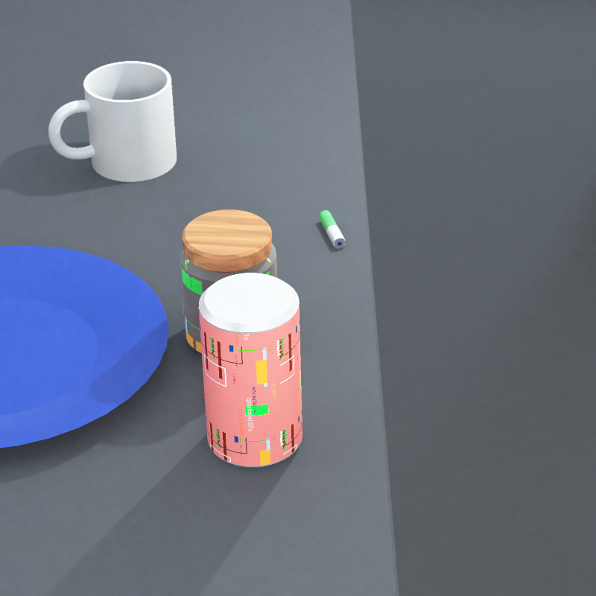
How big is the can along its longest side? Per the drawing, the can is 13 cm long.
13 cm
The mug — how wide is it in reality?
10.3 cm
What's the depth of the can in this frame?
107.4 cm
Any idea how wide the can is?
6.3 cm
